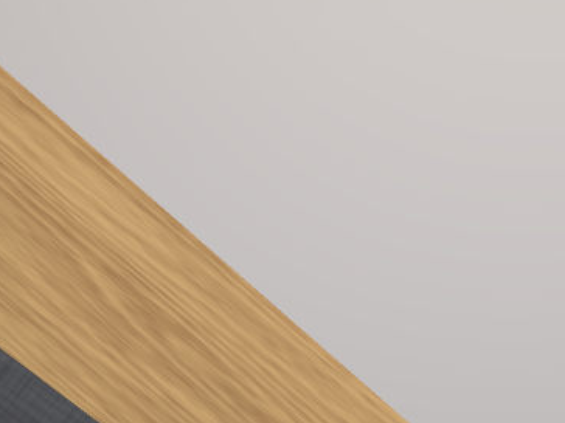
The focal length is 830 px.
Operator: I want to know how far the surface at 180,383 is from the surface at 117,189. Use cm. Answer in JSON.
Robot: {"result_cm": 9}
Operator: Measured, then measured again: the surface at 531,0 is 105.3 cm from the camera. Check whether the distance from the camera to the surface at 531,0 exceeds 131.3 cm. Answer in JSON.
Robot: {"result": false}
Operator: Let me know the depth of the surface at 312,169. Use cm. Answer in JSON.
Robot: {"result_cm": 100.3}
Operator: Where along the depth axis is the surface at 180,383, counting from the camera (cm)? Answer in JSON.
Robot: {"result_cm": 35.9}
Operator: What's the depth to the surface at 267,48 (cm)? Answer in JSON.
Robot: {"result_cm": 99.1}
